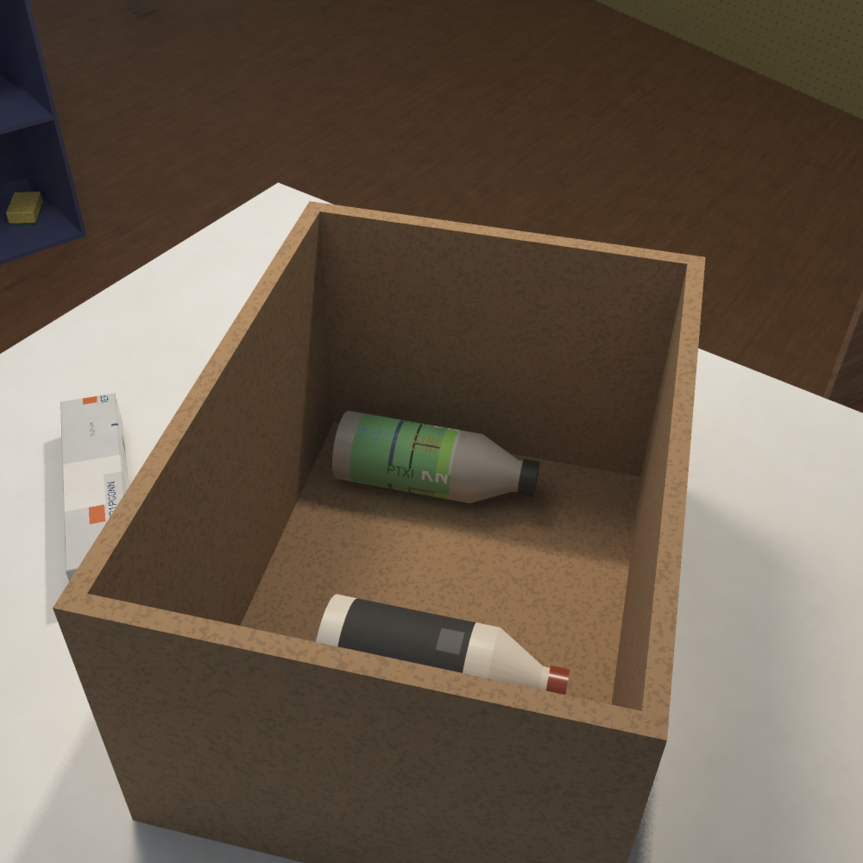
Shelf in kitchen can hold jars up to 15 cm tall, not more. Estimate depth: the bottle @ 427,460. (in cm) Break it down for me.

Actual size ≈ 5.7 cm
Edges: (429, 495), (442, 427)
Apparent size = √((442 − 429)² + (495 − 427)²) = 69 px
Focal length ≈ 1030 px
Depth = focal length × actual size / apparent size = 1030 × 5.7 / 69 = 85.1 cm
